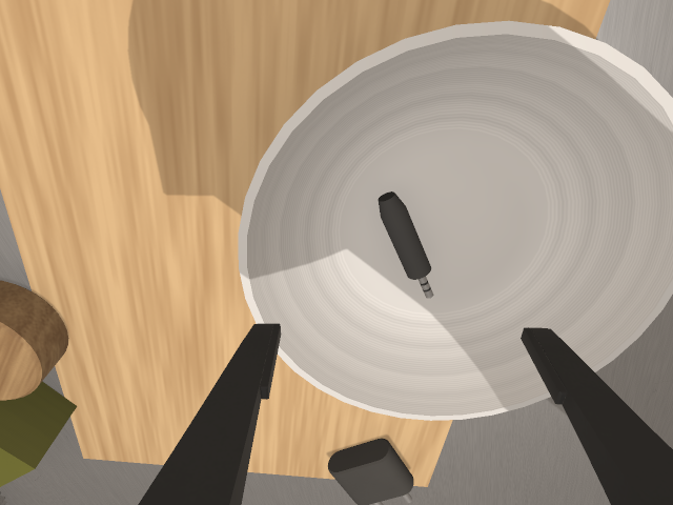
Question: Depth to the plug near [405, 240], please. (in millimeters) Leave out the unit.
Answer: 162

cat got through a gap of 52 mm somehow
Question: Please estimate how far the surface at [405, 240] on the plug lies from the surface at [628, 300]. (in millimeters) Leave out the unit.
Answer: 86

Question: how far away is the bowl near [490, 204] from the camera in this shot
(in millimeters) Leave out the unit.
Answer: 165

